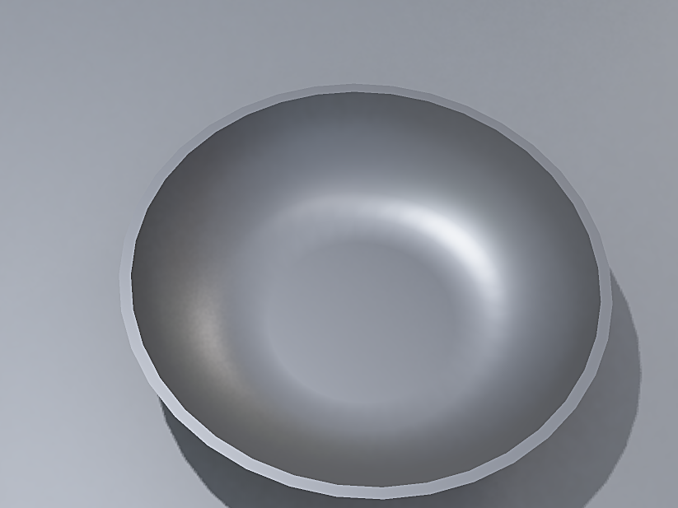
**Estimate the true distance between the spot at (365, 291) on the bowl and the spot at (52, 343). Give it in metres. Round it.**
0.09 m.

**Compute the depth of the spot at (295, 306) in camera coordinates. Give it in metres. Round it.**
0.39 m.

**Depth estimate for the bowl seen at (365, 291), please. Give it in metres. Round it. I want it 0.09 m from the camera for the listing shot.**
0.39 m.

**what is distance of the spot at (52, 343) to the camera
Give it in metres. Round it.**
0.38 m.

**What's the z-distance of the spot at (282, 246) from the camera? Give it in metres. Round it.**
0.4 m.

